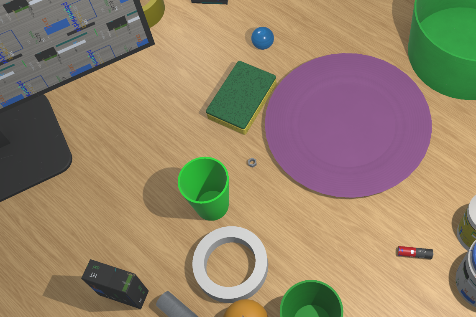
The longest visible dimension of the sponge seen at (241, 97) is 11.7 cm.
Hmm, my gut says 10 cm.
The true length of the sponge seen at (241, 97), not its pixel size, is 11.7 cm.
